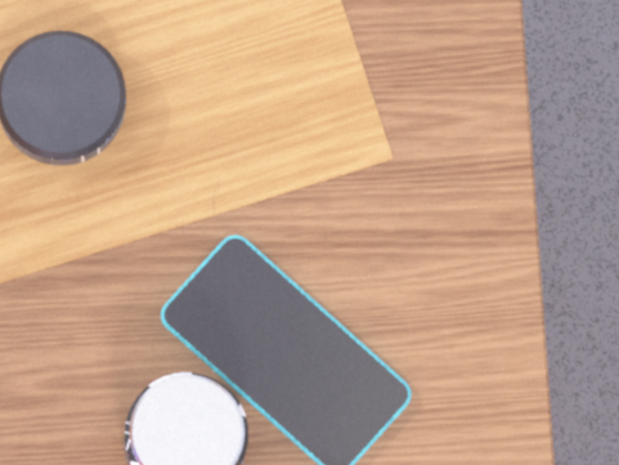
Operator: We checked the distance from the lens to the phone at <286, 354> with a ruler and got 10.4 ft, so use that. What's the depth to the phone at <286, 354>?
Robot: 10.4 ft
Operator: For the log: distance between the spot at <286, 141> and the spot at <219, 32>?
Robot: around 0.3 ft
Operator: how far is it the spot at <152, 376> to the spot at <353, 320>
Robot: around 0.5 ft
